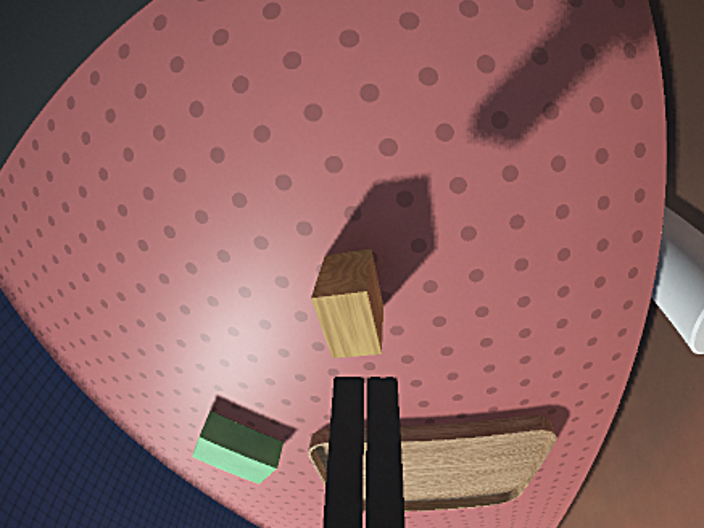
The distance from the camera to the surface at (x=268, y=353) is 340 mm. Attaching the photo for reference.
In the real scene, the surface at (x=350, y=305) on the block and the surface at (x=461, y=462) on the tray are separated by 373 mm, point to point.
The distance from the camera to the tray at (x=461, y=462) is 427 mm.
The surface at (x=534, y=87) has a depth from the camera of 188 mm.
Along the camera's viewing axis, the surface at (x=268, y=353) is 340 mm out.
